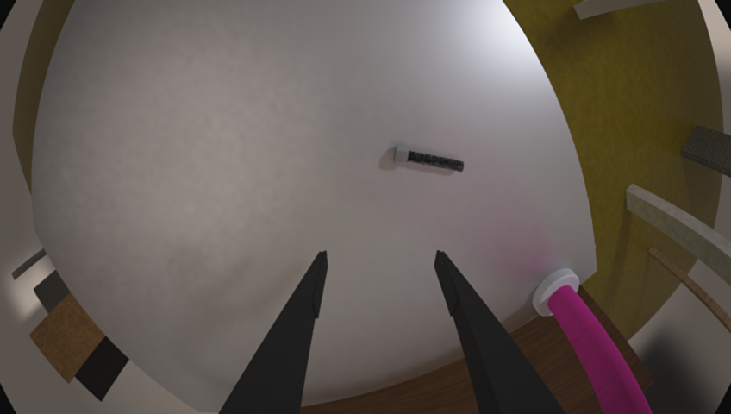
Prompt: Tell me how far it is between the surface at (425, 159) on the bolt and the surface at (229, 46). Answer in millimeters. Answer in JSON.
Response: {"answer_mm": 249}

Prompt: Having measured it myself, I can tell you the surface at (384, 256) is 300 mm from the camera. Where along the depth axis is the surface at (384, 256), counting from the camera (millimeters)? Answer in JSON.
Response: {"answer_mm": 300}

